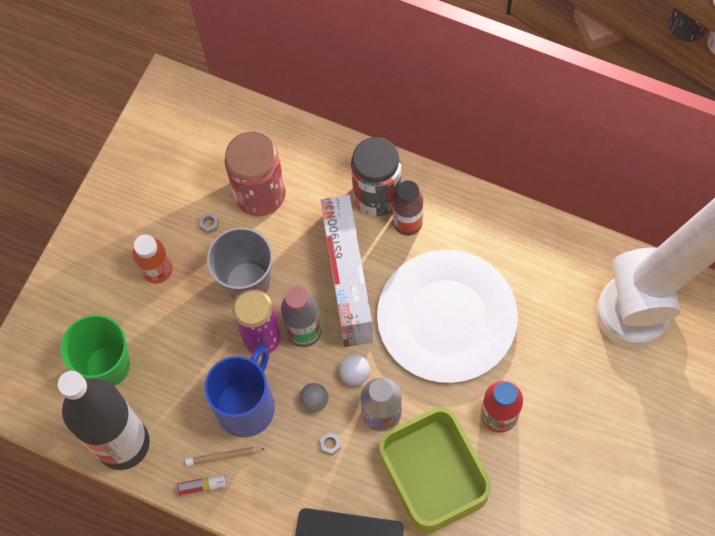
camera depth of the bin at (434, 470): 1.8 metres
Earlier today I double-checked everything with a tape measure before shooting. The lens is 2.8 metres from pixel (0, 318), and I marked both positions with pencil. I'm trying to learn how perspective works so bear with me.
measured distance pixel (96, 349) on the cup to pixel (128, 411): 0.2 metres
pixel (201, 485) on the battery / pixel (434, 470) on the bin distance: 0.3 metres
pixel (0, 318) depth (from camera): 2.8 metres
